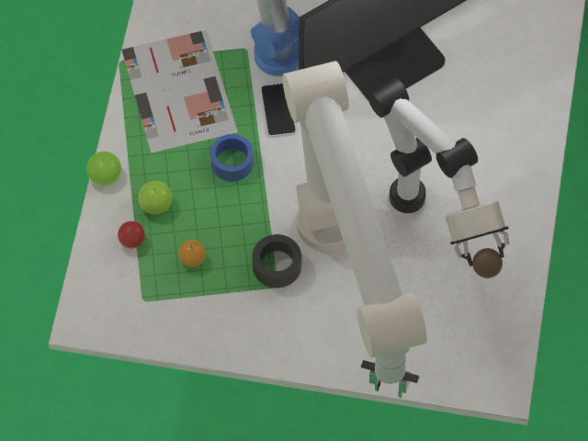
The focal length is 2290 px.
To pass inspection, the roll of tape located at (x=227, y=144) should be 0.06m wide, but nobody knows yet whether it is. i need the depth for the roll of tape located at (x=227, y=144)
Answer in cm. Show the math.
Physical span ≈ 9.8 cm
Edge pixels: (210, 158), (253, 158)
Apparent span = 253 − 210 = 43 px
Distance from the camera = focal length × physical span / apparent span = 2290 × 9.8 / 43 = 521.9 cm
